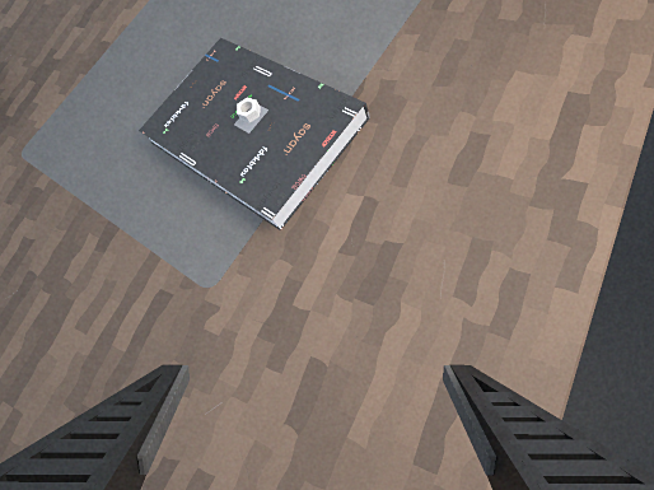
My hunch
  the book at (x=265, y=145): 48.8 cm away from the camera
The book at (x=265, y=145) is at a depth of 42.7 cm.
